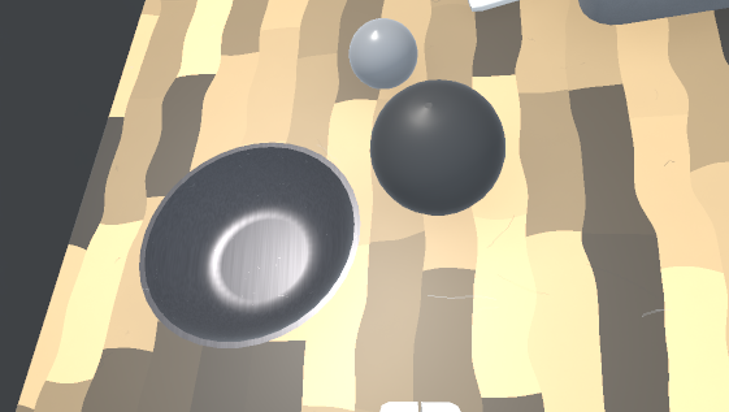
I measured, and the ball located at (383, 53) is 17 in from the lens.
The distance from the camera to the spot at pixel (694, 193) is 15 in.
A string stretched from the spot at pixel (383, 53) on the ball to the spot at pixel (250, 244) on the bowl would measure 6 in.
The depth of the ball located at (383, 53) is 17 in.
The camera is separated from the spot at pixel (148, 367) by 16 in.
